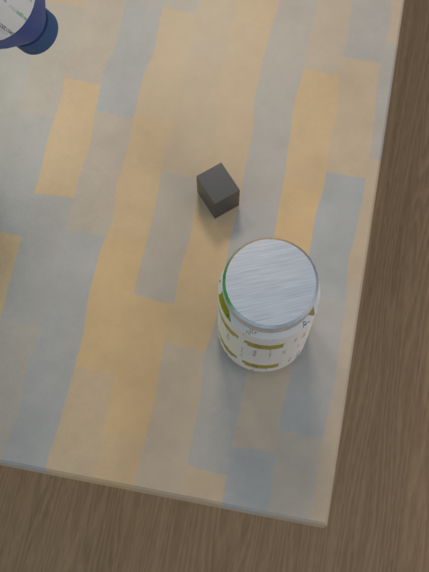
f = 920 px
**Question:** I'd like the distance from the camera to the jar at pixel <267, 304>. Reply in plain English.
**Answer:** The camera sees the jar at pixel <267, 304> at a depth of 25.2 inches.

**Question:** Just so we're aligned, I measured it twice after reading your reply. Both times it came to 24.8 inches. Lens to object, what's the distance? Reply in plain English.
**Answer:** The range from the camera to the jar at pixel <267, 304> is 24.8 inches.

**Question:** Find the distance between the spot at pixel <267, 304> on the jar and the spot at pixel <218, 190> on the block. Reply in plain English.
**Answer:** From the spot at pixel <267, 304> on the jar to the spot at pixel <218, 190> on the block it is 6.3 inches.

